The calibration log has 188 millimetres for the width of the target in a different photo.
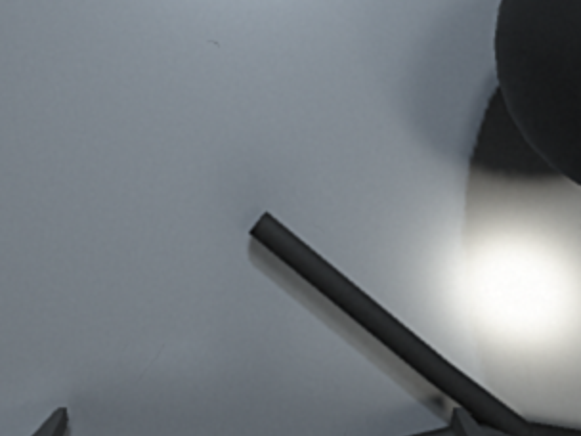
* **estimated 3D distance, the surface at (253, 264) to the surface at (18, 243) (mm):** 56
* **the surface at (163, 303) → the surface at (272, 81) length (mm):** 59
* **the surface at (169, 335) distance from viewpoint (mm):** 134
